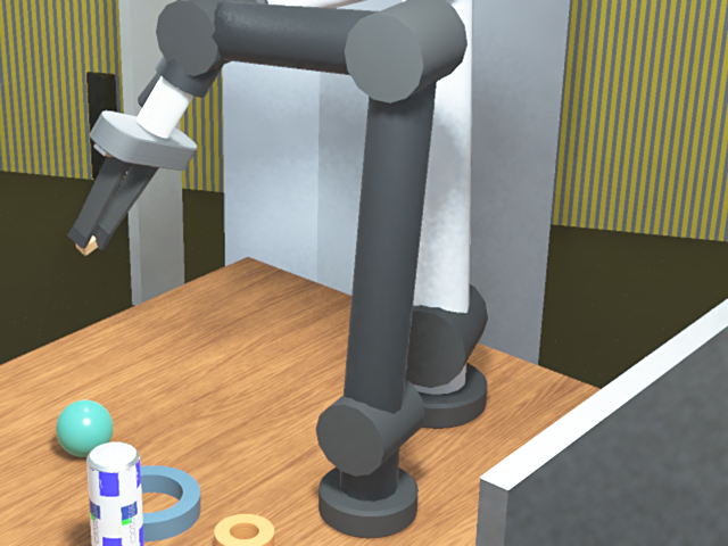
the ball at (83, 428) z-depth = 166 centimetres.
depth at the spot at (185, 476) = 162 centimetres.
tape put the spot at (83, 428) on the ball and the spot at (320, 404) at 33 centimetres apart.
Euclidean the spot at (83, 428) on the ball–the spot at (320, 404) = 33 centimetres.
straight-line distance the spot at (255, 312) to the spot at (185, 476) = 49 centimetres.
